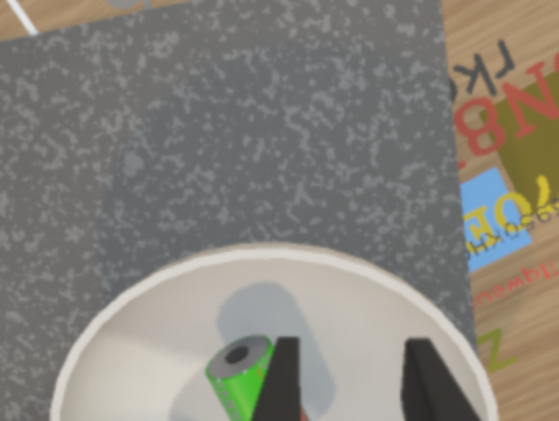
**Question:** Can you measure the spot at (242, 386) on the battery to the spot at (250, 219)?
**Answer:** 0.058 m

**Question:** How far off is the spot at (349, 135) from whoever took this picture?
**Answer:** 0.202 m

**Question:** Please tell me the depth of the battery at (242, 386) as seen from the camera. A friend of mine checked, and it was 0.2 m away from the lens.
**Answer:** 0.2 m

